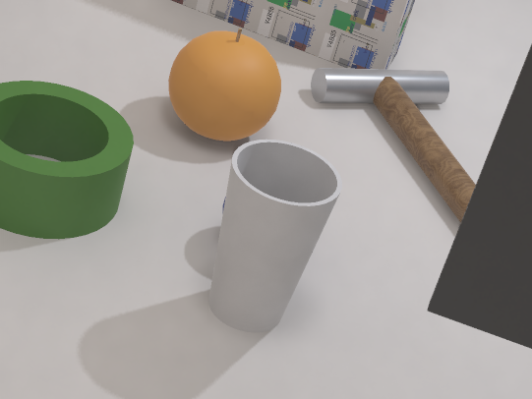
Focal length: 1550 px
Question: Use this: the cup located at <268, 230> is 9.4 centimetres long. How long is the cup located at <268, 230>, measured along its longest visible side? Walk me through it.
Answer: True span ≈ 9.4 cm (given)
There's nothing to calculate: the length is 9.4 cm.
